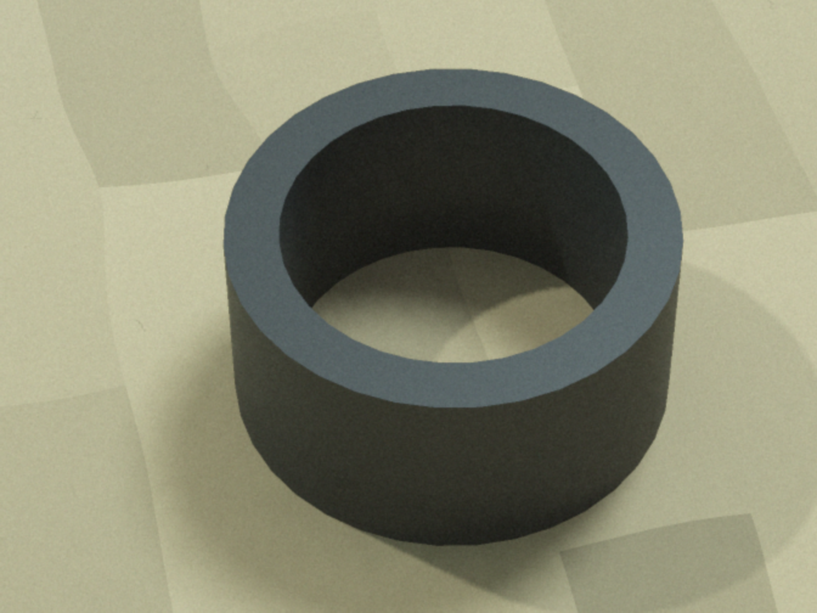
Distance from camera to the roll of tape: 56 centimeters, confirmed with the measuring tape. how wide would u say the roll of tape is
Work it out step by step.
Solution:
Distance from the camera ≈ 56.0 cm (given)
Opposite edges: (229, 307), (676, 307)
Span in the image = 676 - 229 = 447 px
Focal length ≈ 2710 px
Real span = distance from the camera * span in the image / focal length = 56.0 * 447 / 2710 = 9.2 cm
